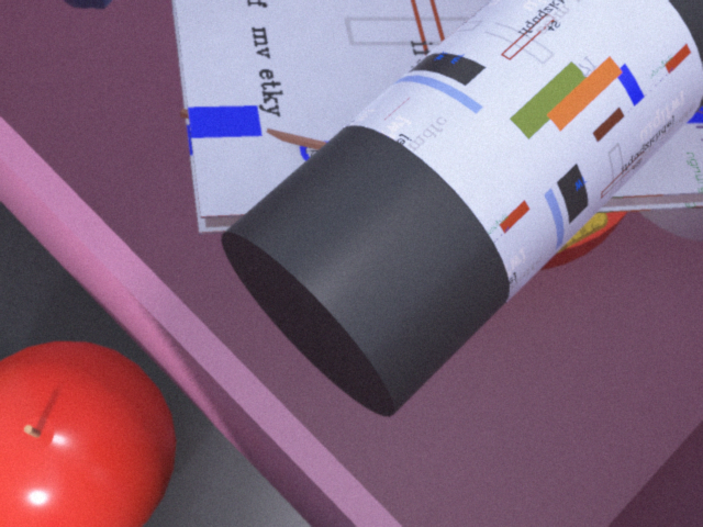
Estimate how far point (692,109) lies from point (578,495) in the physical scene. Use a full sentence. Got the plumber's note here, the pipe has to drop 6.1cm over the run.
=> Taking depth into account, point (578,495) and point (692,109) are 18.9cm apart.
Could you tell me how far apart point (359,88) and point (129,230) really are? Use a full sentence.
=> Point (359,88) and point (129,230) are 15.7cm apart.
